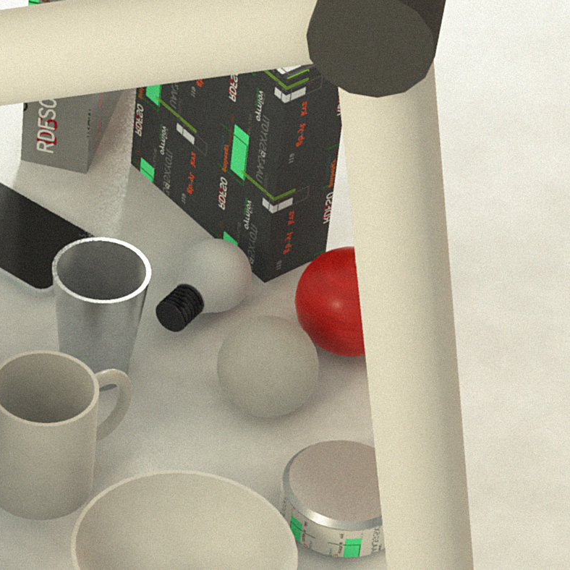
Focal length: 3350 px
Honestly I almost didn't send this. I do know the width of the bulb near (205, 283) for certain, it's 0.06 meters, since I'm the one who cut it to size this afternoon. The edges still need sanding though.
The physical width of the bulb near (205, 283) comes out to 0.06 meters.
